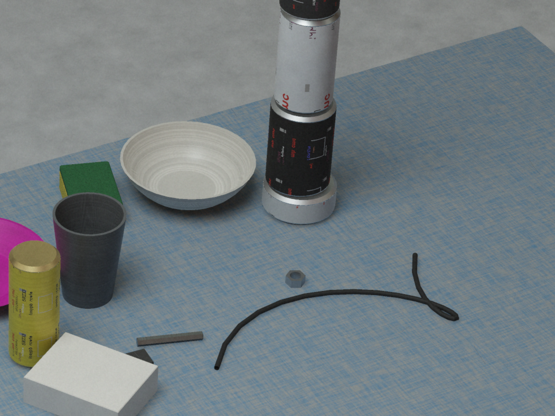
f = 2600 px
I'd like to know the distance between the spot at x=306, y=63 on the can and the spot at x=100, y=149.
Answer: 0.34 meters.
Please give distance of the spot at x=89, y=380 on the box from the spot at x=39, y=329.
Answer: 0.08 meters.
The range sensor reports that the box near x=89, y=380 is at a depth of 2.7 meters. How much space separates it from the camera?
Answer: 2.7 meters.
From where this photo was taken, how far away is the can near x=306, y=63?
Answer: 2.88 meters.
